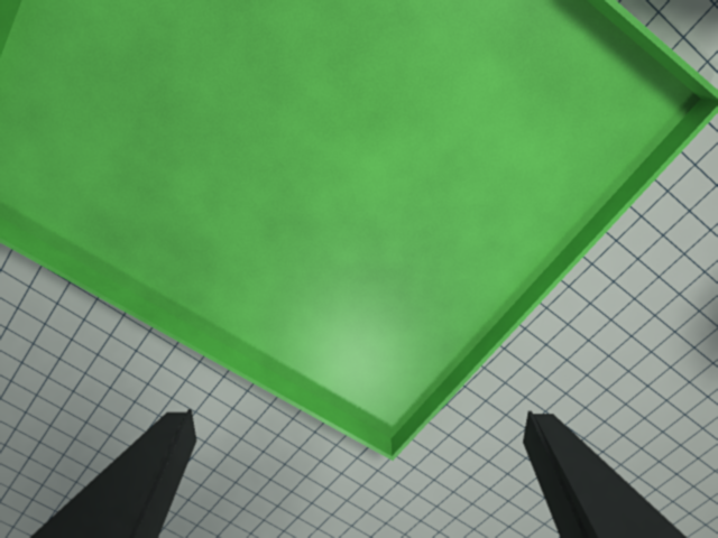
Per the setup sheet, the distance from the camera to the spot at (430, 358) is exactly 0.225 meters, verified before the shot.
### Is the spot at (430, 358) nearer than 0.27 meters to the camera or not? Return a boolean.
true

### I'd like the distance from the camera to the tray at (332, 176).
around 0.195 meters

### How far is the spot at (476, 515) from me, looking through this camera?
around 0.264 meters

